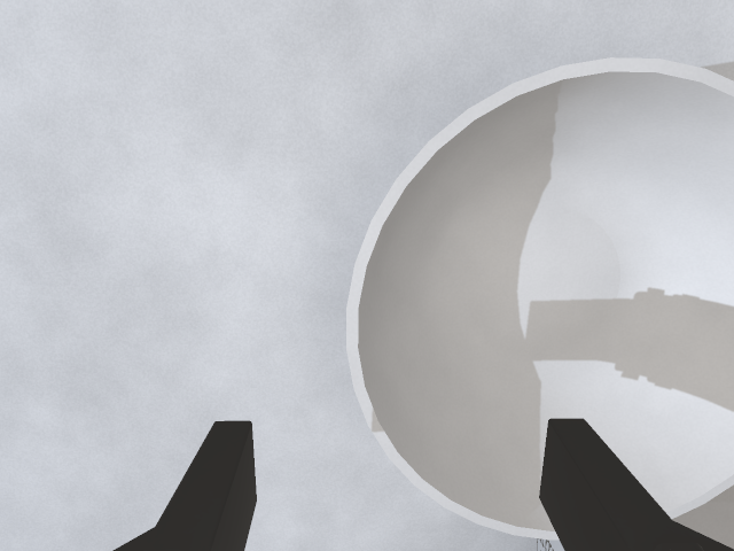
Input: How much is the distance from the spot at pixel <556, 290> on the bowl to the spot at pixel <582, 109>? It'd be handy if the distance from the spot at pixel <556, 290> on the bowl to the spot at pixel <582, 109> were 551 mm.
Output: 62 mm
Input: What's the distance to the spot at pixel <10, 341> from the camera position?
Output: 181 mm
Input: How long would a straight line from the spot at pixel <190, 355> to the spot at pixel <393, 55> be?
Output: 119 mm
